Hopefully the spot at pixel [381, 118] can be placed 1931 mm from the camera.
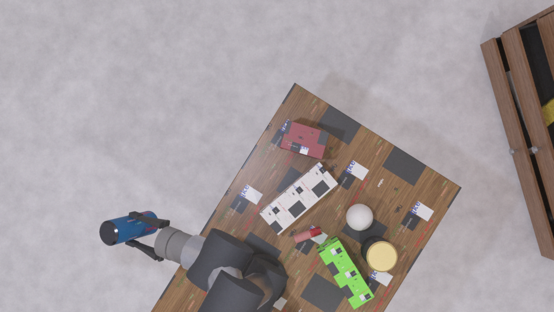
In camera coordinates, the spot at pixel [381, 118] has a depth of 2372 mm.
